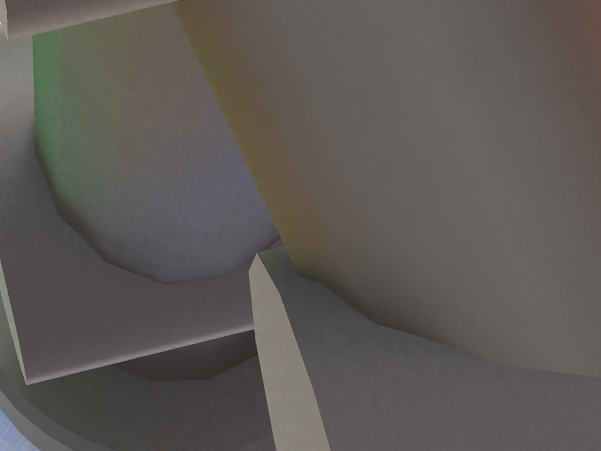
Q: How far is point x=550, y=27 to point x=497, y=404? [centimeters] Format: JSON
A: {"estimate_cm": 6.5}
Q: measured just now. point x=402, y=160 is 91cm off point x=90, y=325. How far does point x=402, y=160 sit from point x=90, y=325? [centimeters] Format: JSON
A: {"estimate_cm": 91}
